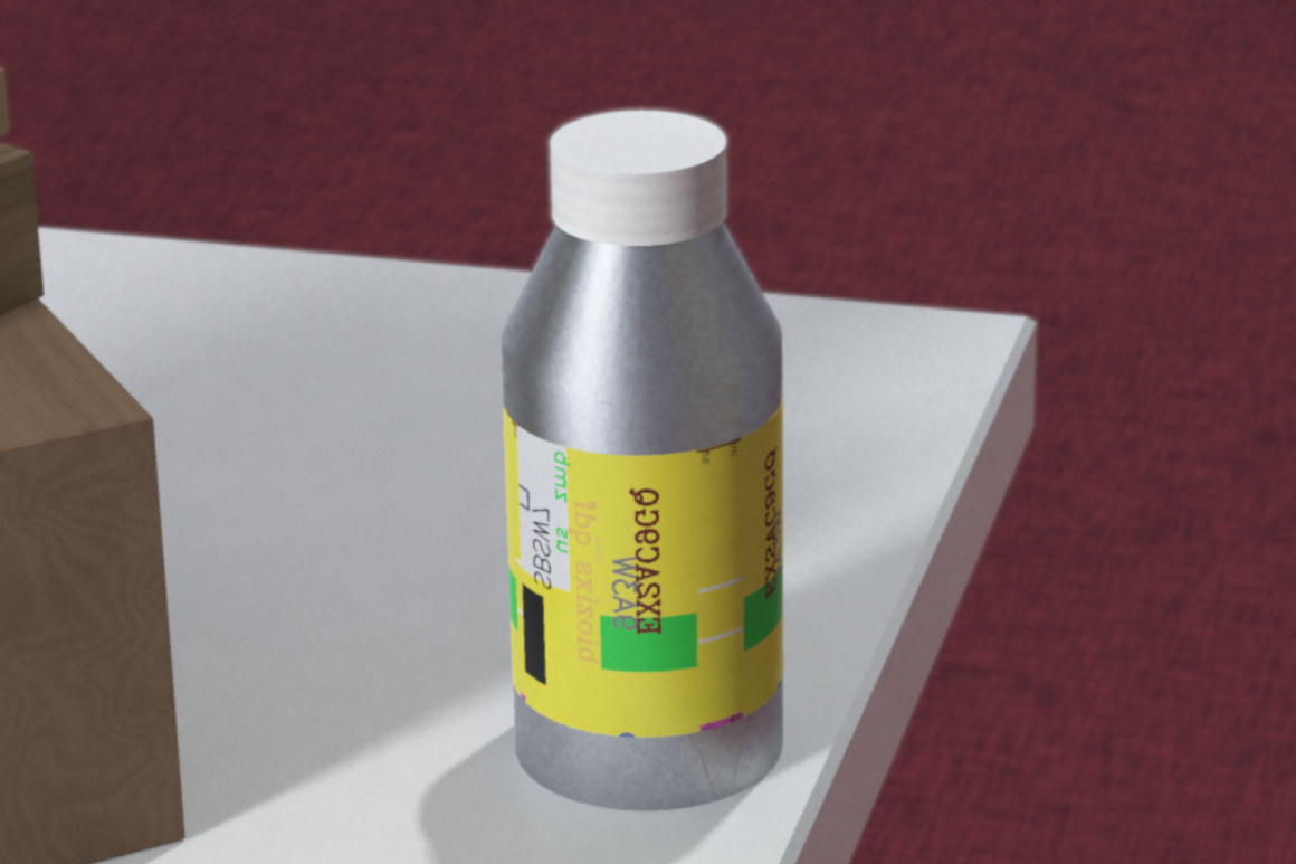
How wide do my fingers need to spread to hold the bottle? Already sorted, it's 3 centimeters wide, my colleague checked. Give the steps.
Real size = 3.0 cm (given)
So the width is 3.0 cm.
